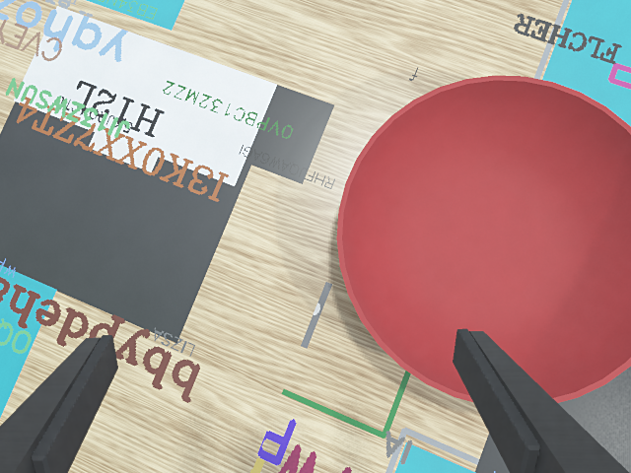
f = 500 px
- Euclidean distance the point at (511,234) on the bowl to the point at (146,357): 24.8 cm
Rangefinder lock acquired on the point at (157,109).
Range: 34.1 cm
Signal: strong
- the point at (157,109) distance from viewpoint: 34.1 cm
